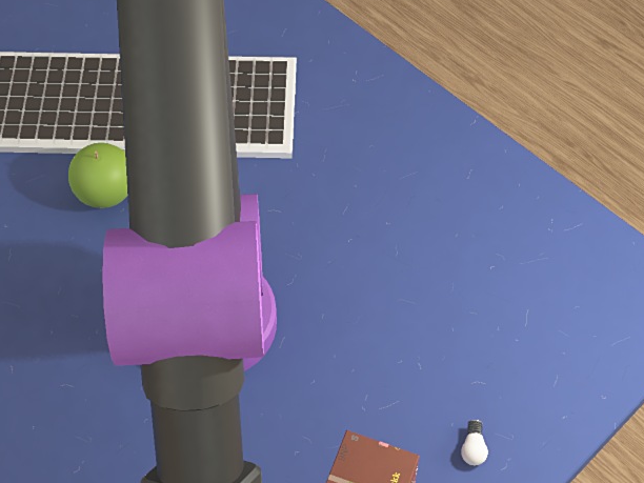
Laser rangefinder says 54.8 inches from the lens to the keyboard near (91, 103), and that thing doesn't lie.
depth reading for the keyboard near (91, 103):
54.8 inches
